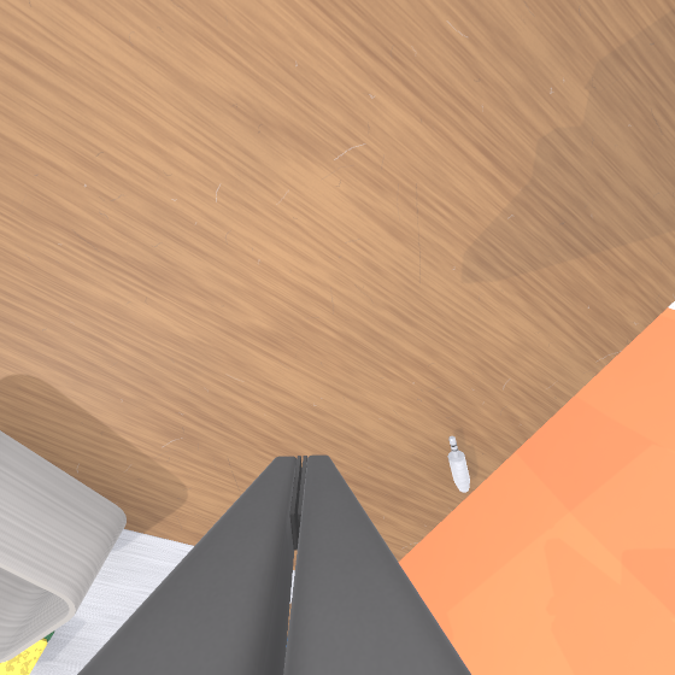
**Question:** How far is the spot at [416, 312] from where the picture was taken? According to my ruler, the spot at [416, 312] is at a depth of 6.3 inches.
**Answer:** 6.3 inches

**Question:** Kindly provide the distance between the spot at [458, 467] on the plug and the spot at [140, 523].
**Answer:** 7.5 inches

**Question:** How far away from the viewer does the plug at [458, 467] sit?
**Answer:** 7.4 inches

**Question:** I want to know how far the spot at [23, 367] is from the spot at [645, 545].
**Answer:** 21.5 inches

